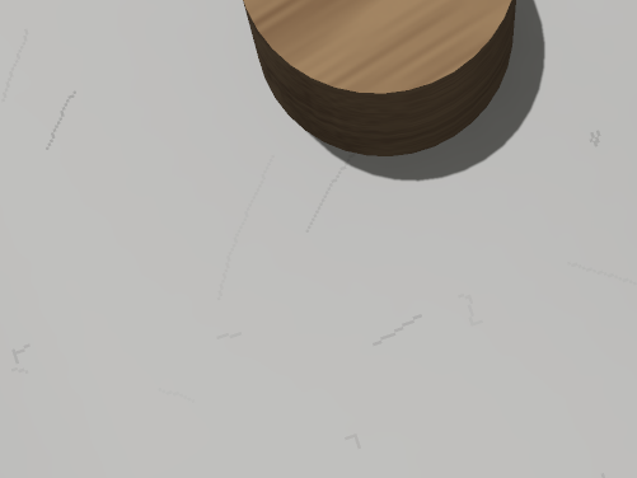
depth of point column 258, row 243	0.41 m
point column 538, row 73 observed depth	0.41 m
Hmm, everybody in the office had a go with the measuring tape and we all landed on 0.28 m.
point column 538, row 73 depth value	0.28 m
